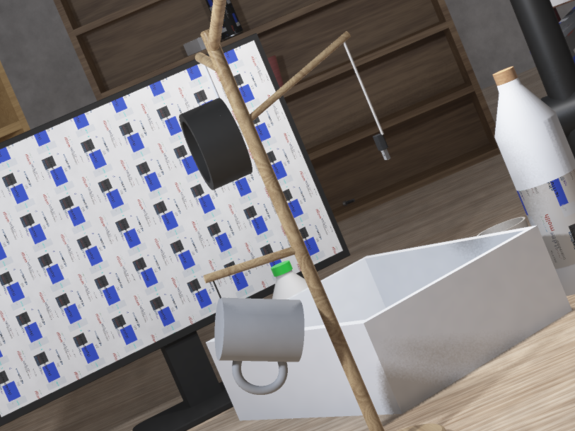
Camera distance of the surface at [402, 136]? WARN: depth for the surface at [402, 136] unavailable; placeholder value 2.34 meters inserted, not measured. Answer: 4.25 meters
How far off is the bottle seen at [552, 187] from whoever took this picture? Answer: 2.36 meters
